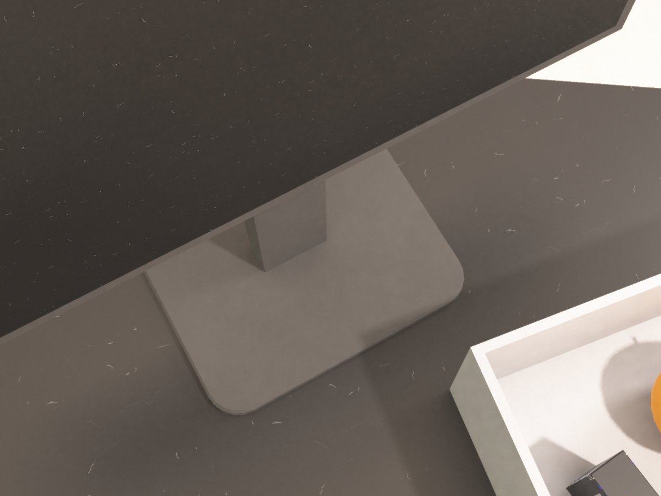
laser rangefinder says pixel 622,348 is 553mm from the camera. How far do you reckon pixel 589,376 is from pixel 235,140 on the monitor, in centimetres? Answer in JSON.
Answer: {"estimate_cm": 27}
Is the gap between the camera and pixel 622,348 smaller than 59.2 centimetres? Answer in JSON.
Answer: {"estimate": true}
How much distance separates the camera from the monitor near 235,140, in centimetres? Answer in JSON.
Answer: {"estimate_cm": 39.1}
